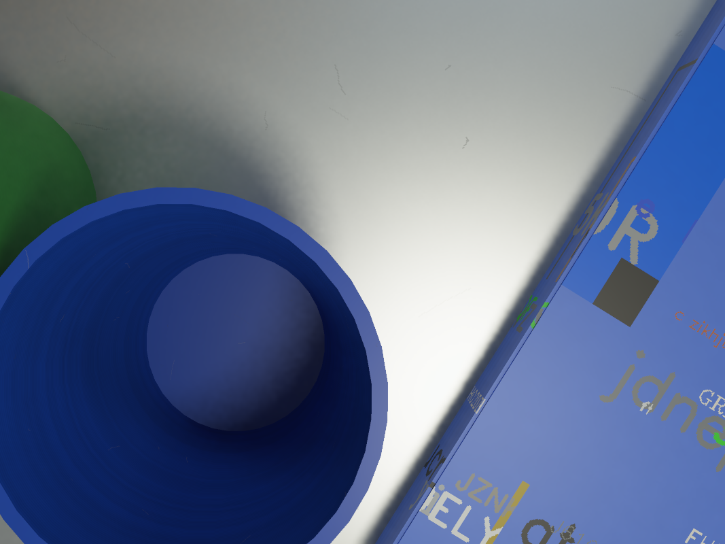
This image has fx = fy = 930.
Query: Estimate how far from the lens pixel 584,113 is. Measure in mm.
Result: The range from the camera to pixel 584,113 is 254 mm.
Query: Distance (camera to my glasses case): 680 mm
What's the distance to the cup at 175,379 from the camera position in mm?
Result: The z-distance from the camera to the cup at 175,379 is 253 mm.
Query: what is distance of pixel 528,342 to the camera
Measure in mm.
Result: The depth of pixel 528,342 is 236 mm.
